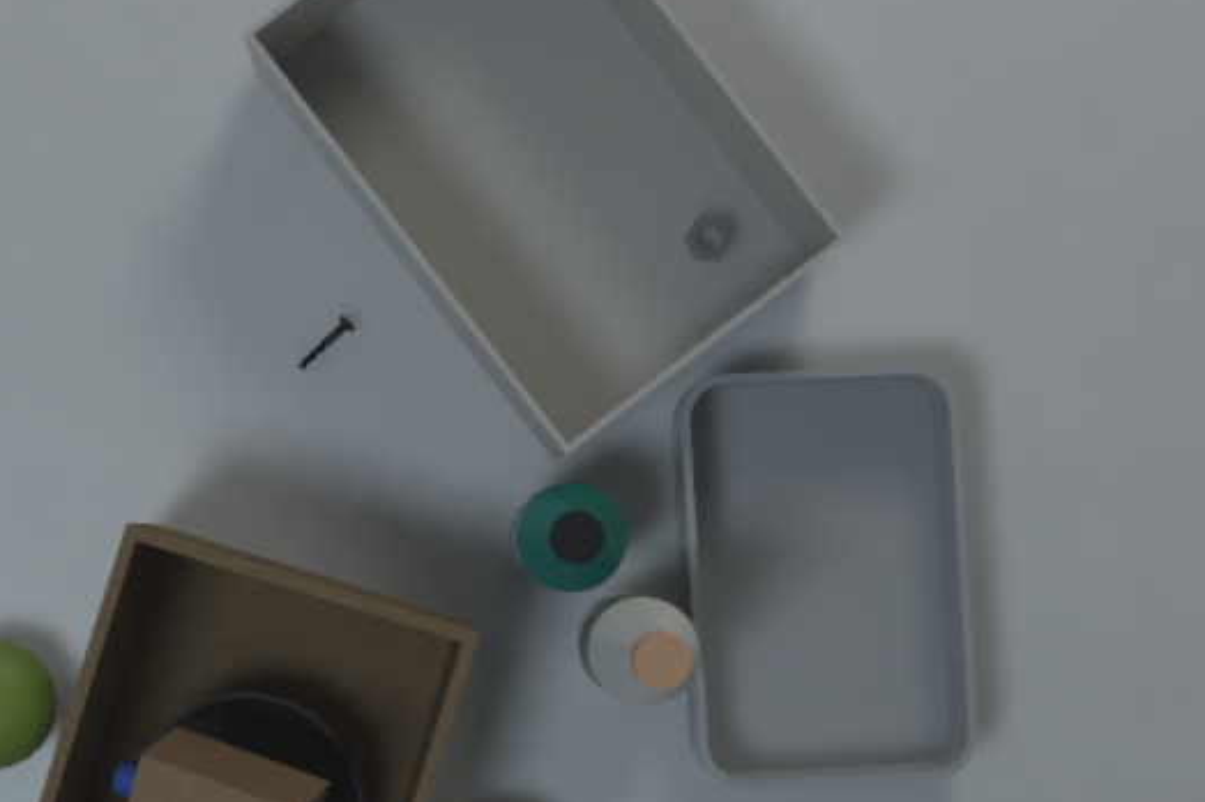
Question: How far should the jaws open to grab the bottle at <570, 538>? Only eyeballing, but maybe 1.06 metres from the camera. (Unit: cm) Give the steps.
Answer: Depth: about 147.8 cm
Endpoints: (510, 536), (625, 536)
Size in the image = 625 - 510 = 115 px
Focal length: about 2610 px
True size = depth * size in the image / focal length = 147.8 * 115 / 2610 = 6.5 cm
